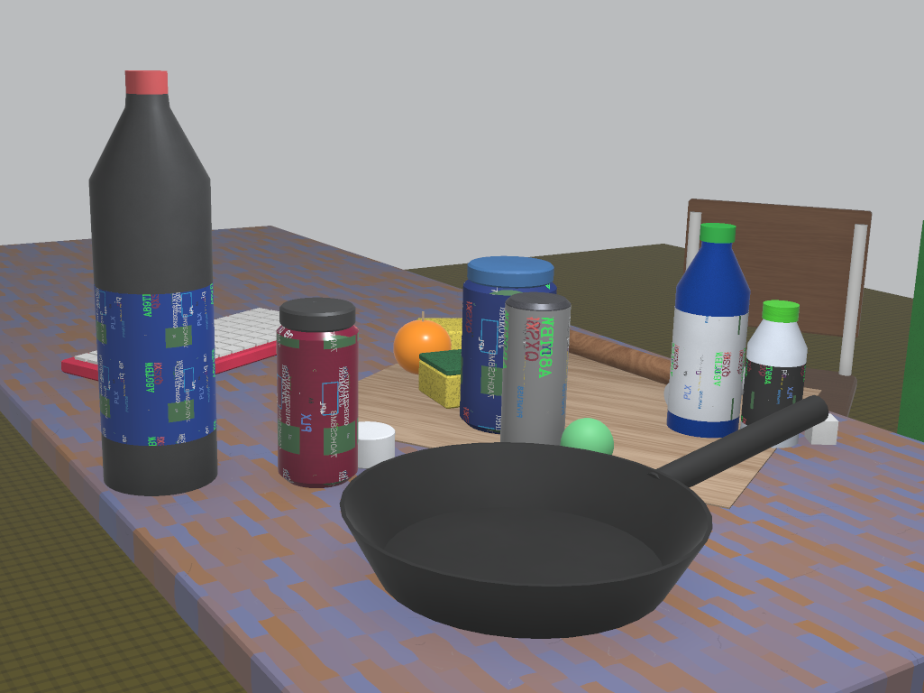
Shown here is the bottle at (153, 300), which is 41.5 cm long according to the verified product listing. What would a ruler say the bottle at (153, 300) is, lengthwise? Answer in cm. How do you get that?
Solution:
Physical size = 41.5 cm (given)
There's nothing to calculate: the length is 41.5 cm.
